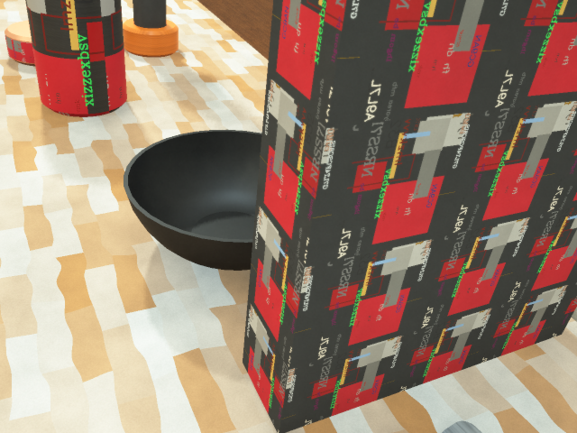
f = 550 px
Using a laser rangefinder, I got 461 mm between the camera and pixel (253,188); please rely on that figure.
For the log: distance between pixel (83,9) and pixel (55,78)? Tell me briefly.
Straight-line distance, pixel (83,9) to pixel (55,78): 76 mm.
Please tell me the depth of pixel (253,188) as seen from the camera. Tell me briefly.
The camera sees pixel (253,188) at a depth of 461 mm.
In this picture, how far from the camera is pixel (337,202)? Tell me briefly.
The camera is separated from pixel (337,202) by 212 mm.
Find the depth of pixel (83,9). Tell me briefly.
The depth of pixel (83,9) is 510 mm.
